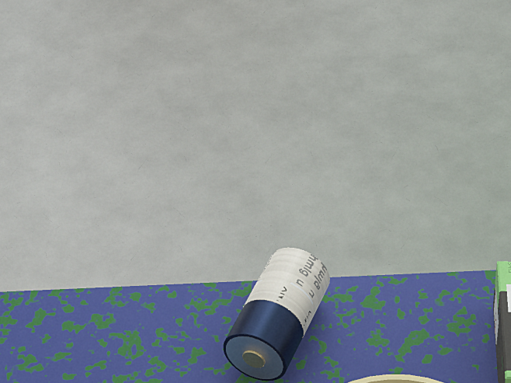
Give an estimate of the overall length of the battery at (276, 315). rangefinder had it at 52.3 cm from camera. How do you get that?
Distance from the camera = 52.3 cm (as stated)
Opposite edges: (245, 374), (307, 251)
Span in pixels = sqrt((307 - 245)**2 + (374 - 251)**2) = 138 px
Focal length ~ 1380 px
Real span = distance from the camera * span in pixels / focal length = 52.3 * 138 / 1380 = 5.2 cm
